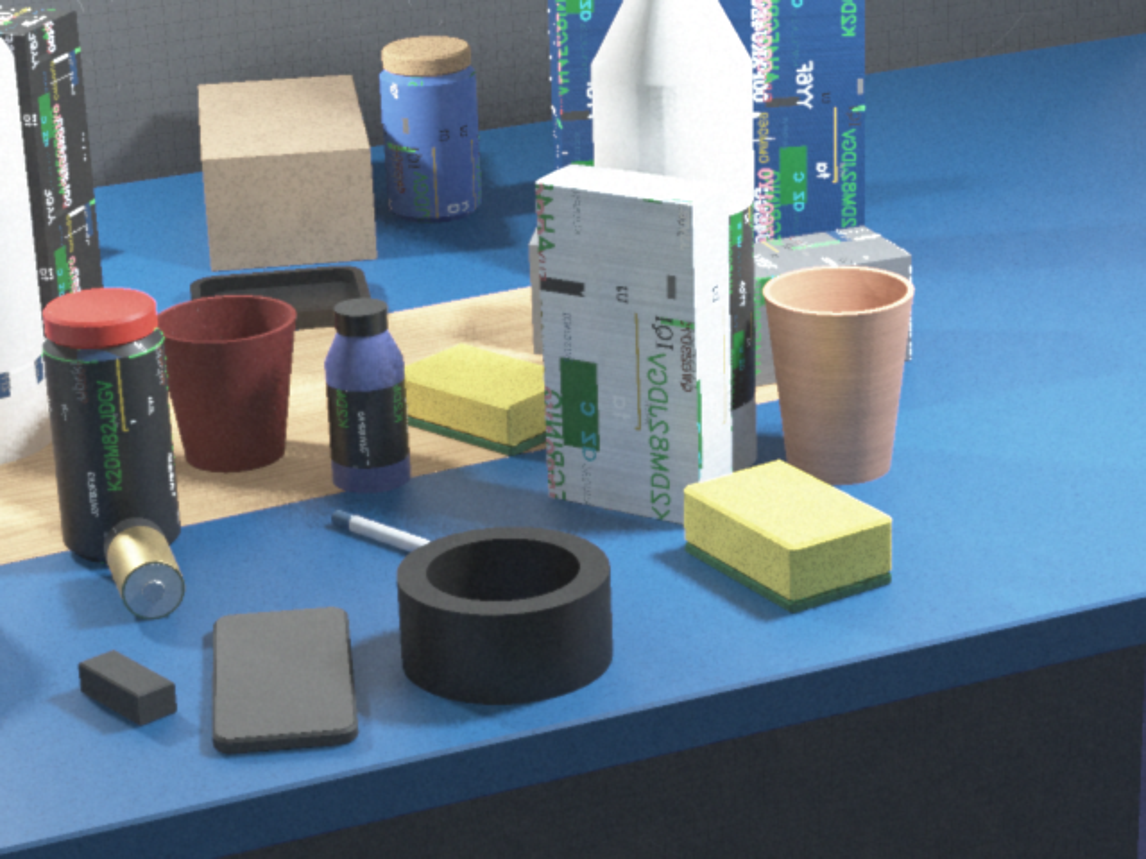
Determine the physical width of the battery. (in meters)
Approximately 0.03 m
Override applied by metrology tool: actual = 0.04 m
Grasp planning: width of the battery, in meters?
0.04 m
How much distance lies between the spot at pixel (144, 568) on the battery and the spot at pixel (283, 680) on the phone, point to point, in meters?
Approximately 0.15 m
